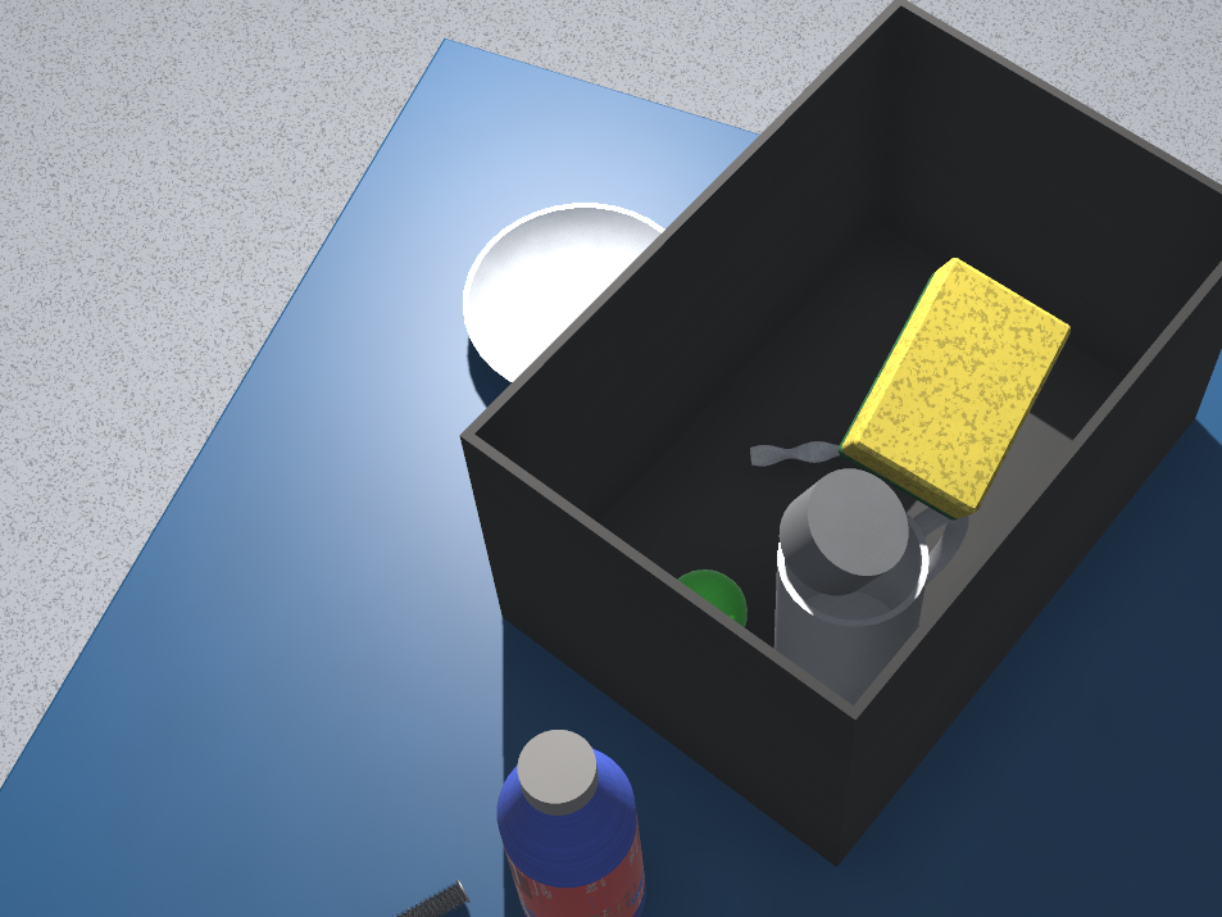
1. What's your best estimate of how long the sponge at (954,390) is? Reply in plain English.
About 0.1 meters.
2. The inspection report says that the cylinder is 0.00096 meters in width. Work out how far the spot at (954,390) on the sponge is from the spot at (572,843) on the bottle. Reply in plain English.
Straight line: 0.25 meters.
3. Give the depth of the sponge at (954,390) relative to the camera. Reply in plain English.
It's 0.89 meters away.
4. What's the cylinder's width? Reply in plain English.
It looks closer to 0.05 meters, so I'd double-check that 0.00096 meters.
